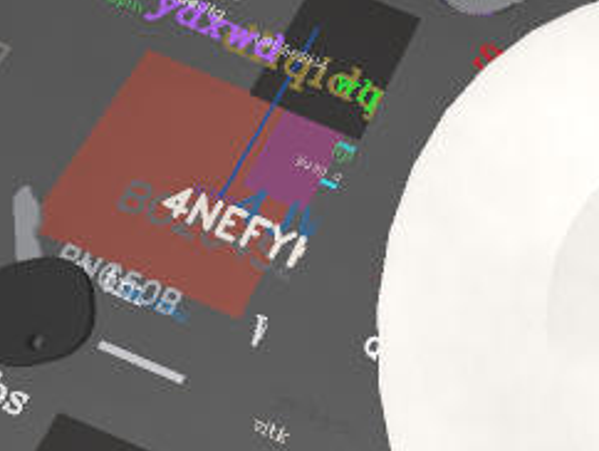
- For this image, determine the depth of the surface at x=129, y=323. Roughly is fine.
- 17 centimetres
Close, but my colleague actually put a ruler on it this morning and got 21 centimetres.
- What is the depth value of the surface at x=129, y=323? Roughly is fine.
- 21 centimetres
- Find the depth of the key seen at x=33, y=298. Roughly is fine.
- 21 centimetres
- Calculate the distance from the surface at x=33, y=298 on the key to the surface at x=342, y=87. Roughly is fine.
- 13 centimetres
